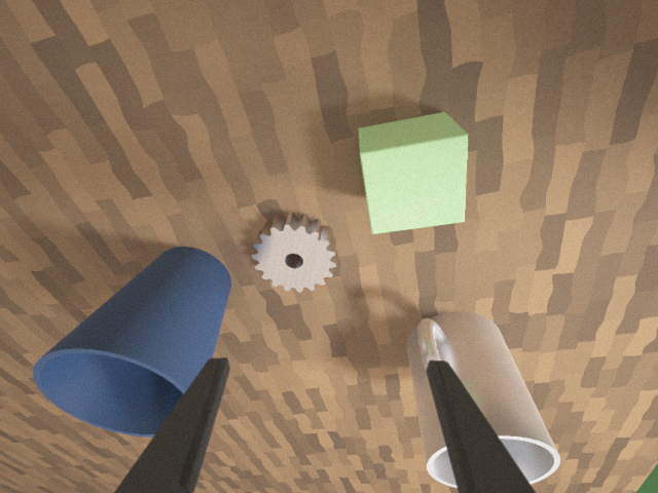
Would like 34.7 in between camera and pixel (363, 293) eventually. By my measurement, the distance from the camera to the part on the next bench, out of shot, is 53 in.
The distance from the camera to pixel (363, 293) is 9.2 in.
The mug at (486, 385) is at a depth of 7.5 in.
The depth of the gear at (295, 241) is 7.6 in.
